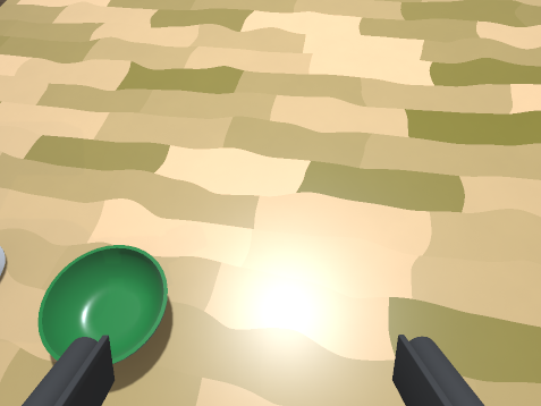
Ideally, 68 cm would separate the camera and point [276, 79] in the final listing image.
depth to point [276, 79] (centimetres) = 46.4
